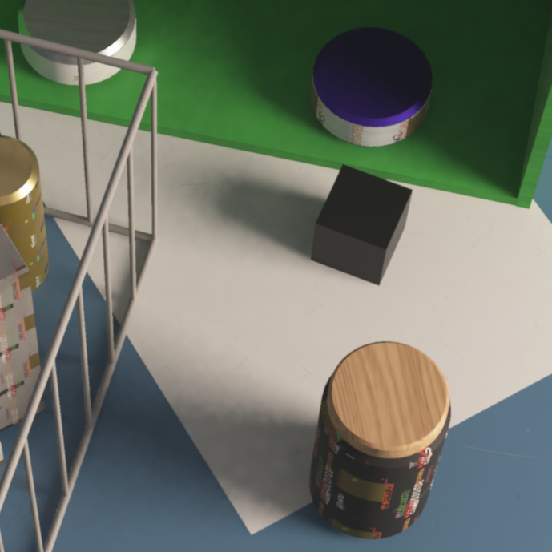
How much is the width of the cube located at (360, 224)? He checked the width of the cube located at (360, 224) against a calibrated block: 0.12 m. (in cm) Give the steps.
Physical span ≈ 12.0 cm (given)
No estimate is needed, so the answer is 12.0 cm.
